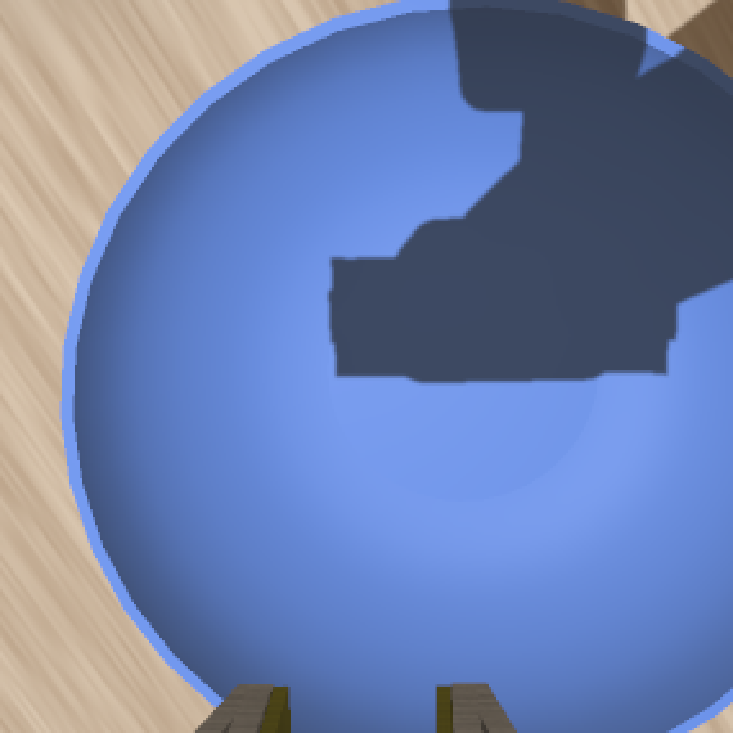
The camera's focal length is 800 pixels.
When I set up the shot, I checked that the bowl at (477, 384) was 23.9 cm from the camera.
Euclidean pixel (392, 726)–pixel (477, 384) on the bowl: 9.6 cm
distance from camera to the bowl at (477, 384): 23.9 cm
